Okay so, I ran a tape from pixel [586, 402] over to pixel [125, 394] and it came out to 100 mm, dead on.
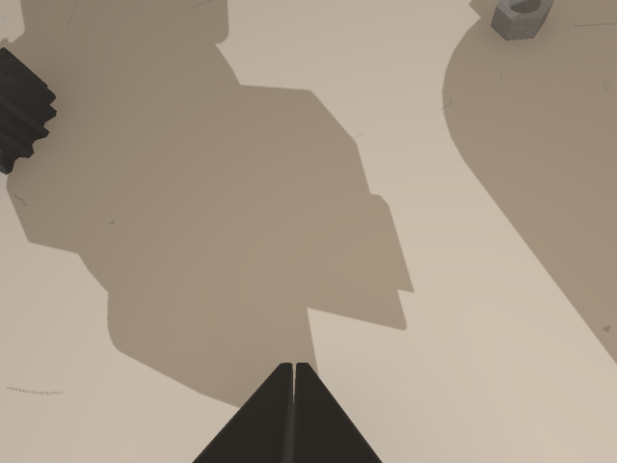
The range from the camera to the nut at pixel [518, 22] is 102 mm.
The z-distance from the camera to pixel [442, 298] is 83 mm.
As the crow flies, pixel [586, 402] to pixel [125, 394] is 100 mm.
